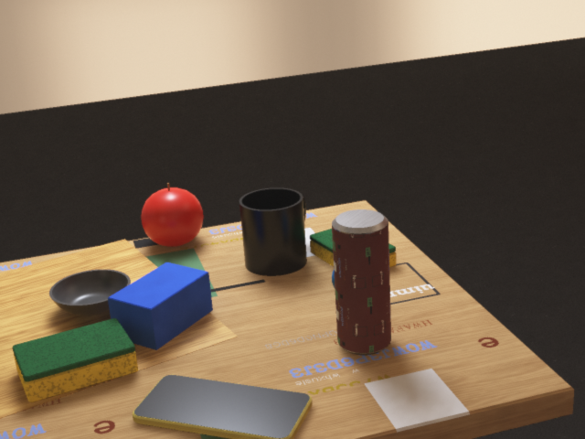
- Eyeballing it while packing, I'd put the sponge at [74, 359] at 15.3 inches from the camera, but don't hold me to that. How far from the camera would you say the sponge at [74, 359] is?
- 32.8 inches
